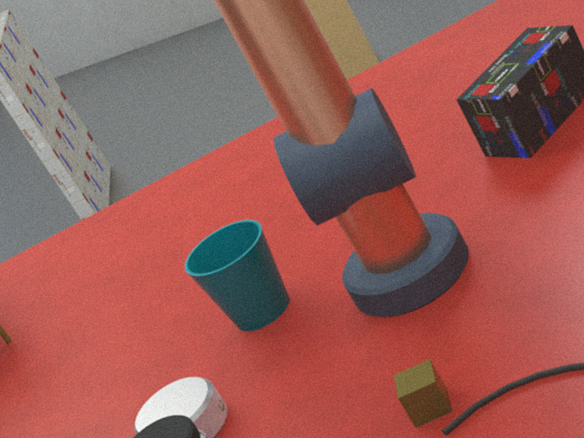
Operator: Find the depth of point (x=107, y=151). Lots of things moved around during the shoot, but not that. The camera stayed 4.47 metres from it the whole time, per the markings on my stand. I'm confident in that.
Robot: Depth: 4.47 metres.
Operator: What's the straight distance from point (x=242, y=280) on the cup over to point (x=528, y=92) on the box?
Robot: I get 0.35 metres.
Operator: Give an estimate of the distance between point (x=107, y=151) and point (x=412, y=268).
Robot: 3.24 metres
